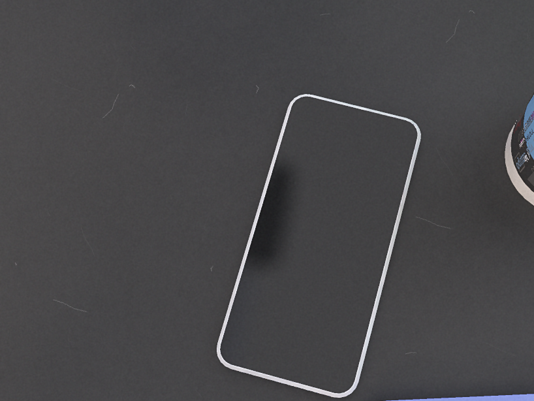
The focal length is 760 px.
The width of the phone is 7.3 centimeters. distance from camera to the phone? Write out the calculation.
Actual size: about 7.3 cm (from the question)
Endpoints: (253, 225), (389, 262)
Apparent size = sqrt((389 - 253)^2 + (262 - 225)^2) = 141 px
Distance = focal length * actual size / apparent size = 760 * 7.3 / 141 = 39.3 cm
